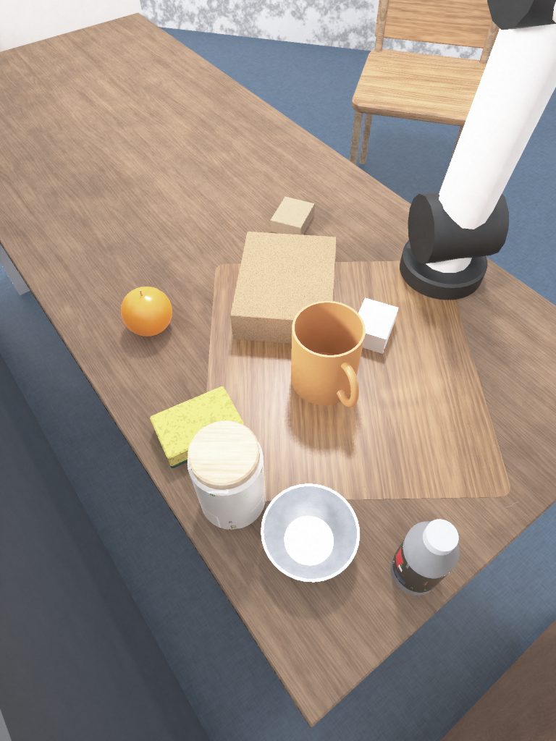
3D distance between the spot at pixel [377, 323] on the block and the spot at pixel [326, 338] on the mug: 8 centimetres
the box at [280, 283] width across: 14 centimetres
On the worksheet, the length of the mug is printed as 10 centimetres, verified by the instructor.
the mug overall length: 10 centimetres
